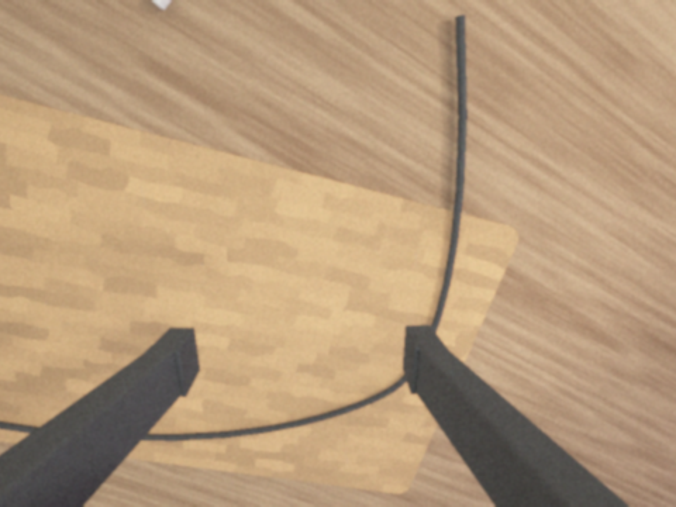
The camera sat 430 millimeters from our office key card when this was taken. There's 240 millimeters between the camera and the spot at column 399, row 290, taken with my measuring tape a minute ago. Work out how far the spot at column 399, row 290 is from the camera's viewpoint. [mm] 240
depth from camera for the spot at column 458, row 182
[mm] 215
